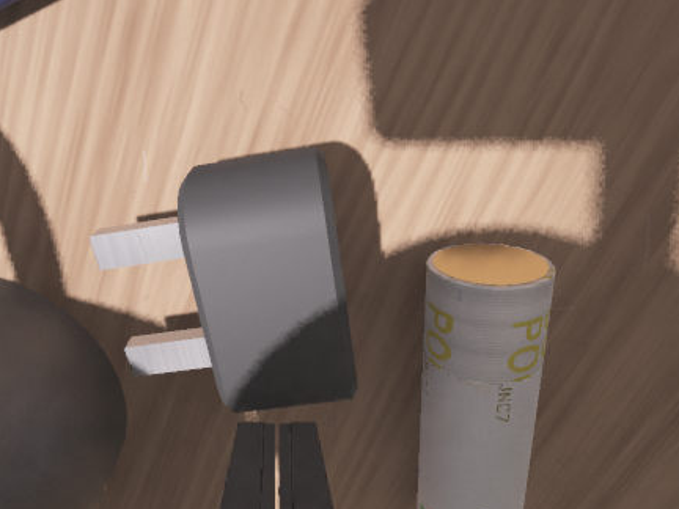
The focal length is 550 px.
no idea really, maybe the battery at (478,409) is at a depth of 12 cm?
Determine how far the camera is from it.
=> 9.8 cm
